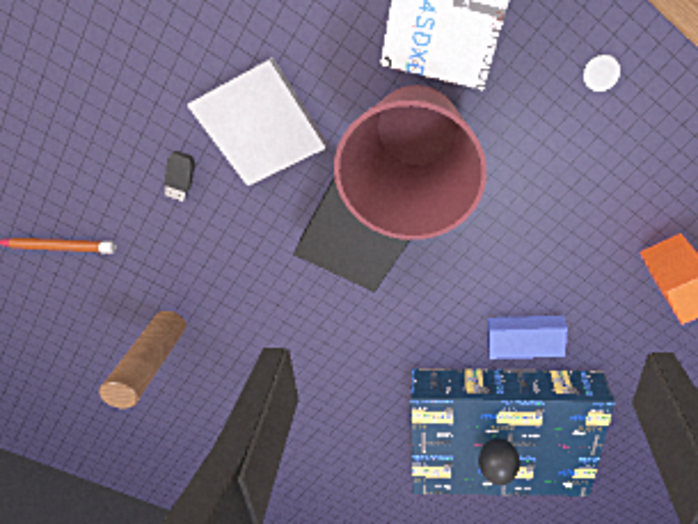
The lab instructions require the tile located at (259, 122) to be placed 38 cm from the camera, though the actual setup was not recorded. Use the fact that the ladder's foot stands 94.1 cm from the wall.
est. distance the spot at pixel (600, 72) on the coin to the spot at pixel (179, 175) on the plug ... 32.5 cm
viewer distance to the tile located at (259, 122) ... 36.3 cm
